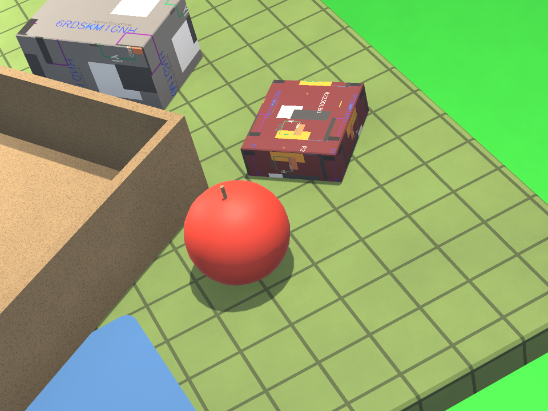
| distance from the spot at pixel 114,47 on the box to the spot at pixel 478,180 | 30.3 centimeters. |
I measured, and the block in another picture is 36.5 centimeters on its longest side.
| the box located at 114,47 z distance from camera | 84.7 centimeters. |
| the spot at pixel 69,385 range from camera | 69.1 centimeters. |
